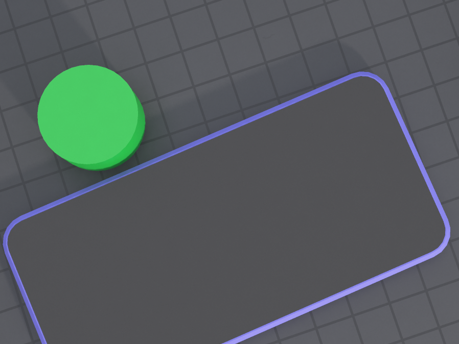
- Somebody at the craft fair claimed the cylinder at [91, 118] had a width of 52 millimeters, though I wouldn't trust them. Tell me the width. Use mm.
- 38 millimeters
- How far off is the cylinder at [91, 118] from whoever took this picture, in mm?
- 377 millimeters
